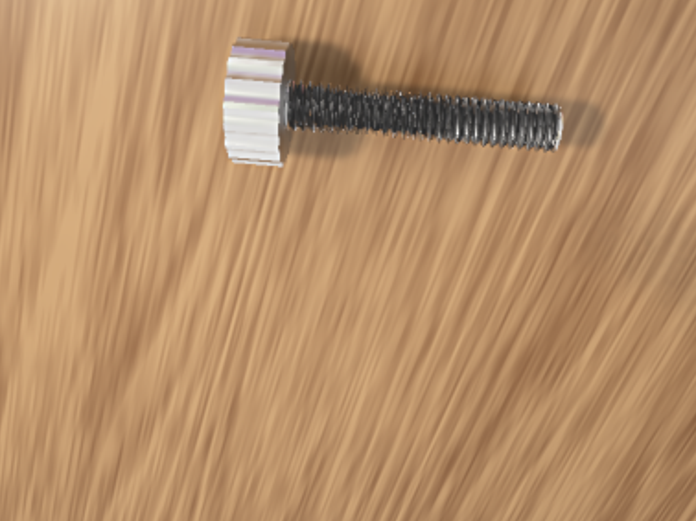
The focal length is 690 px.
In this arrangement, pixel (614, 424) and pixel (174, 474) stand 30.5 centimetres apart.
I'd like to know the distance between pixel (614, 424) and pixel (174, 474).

30.5 centimetres.

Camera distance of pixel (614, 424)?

~46 centimetres.

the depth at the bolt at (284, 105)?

~32.3 centimetres.

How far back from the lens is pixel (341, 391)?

~45.9 centimetres.

